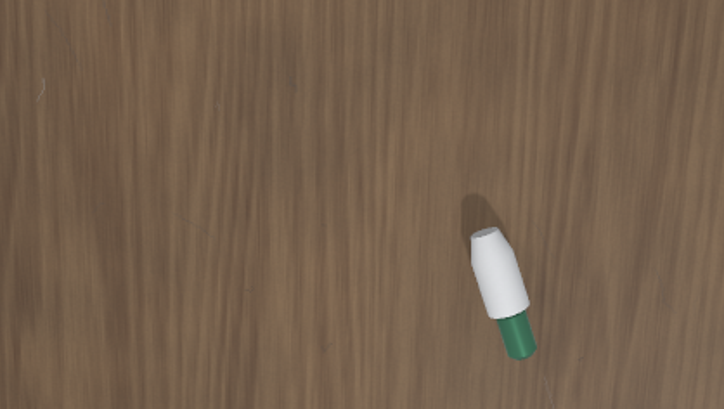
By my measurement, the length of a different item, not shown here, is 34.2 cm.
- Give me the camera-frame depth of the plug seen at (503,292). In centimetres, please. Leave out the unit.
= 18.5
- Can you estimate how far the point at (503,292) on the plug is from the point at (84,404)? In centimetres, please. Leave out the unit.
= 12.8
